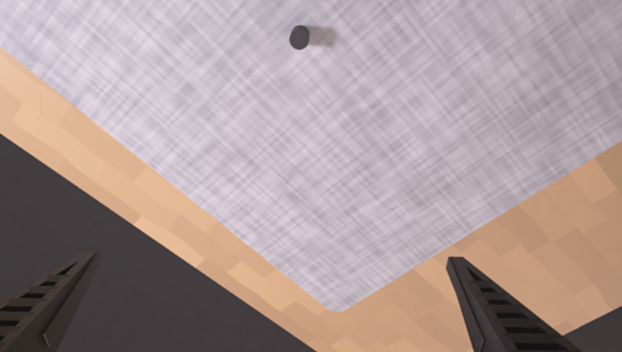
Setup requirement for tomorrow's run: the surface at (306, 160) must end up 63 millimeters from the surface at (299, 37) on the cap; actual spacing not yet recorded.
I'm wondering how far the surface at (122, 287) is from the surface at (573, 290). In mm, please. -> 1502 millimeters
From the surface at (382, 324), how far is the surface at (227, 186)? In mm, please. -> 263 millimeters
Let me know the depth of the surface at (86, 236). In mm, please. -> 1465 millimeters
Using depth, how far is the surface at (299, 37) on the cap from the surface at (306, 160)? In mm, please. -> 123 millimeters
